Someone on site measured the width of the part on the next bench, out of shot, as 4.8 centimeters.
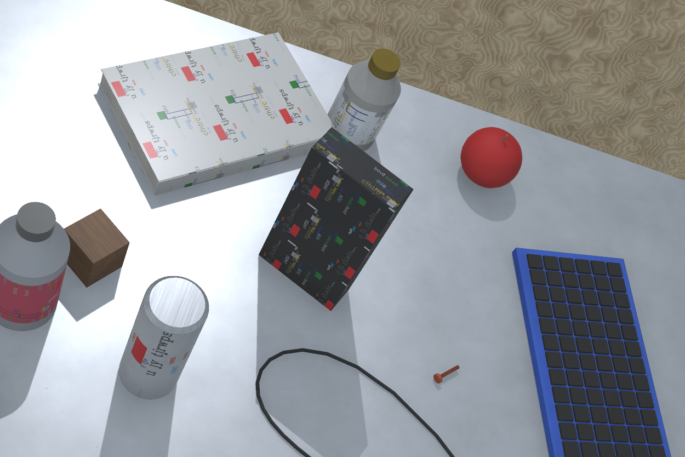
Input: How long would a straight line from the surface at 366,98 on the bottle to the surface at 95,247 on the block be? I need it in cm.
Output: around 31.8 centimeters
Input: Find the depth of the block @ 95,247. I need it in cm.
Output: around 103.3 centimeters
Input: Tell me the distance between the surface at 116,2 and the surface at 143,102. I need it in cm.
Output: around 15.5 centimeters
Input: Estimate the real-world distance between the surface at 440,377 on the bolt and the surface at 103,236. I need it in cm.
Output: around 34.4 centimeters
